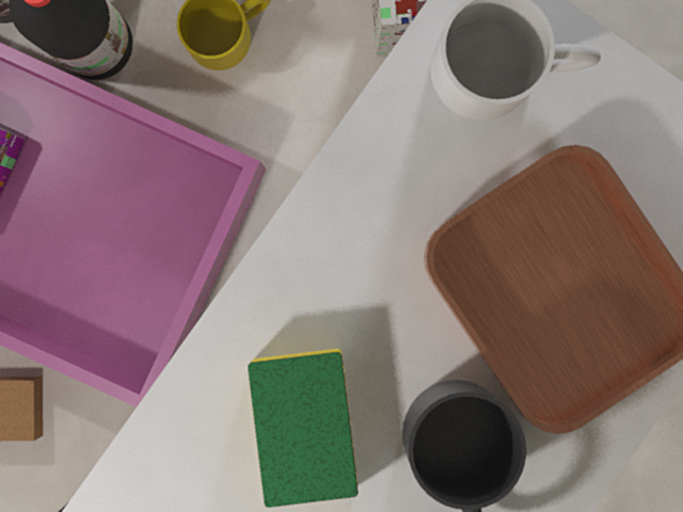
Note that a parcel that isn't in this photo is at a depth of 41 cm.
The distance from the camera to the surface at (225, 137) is 155.1 cm.
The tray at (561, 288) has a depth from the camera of 91.8 cm.
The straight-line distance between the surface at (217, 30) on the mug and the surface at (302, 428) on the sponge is 77.7 cm.
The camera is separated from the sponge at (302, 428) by 88.2 cm.
